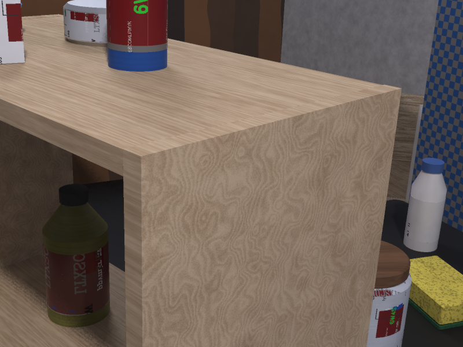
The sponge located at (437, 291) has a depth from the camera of 76.9 cm.
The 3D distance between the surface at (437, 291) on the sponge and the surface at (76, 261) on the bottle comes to 41.6 cm.
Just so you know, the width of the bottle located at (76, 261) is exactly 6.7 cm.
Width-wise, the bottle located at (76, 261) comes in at 6.7 cm.
